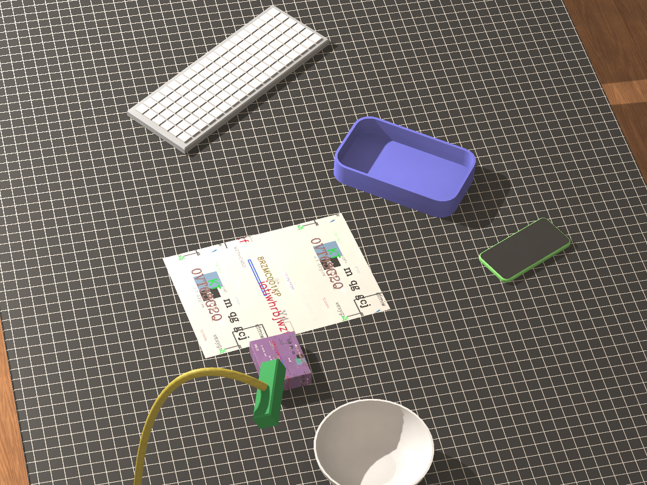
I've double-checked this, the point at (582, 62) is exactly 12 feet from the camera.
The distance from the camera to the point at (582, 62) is 12 feet.
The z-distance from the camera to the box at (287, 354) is 10.4 feet.
